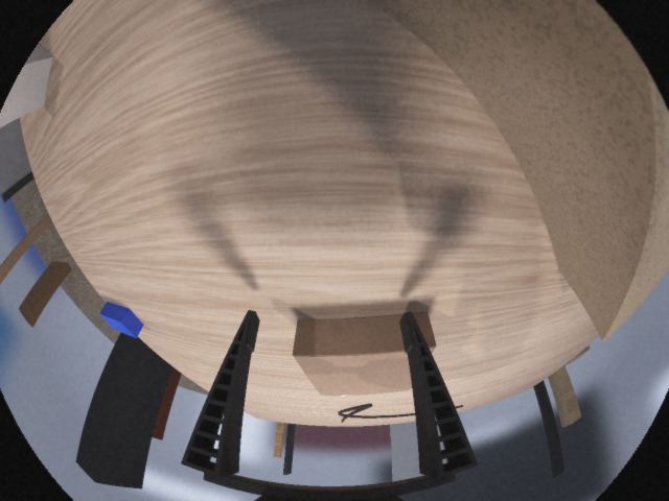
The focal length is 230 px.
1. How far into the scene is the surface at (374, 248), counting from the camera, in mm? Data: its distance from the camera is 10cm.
100mm.
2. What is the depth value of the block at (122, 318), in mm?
146mm.
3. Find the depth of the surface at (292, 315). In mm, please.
136mm.
